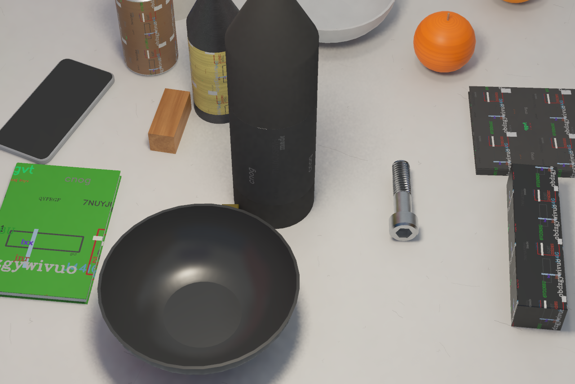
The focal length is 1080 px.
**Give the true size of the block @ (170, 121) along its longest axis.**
My estimate is 3.1 in.

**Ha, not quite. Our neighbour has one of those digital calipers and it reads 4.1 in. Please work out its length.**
It's 4.1 in long.

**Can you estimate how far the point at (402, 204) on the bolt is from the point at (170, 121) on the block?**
It comes to 14.8 in.

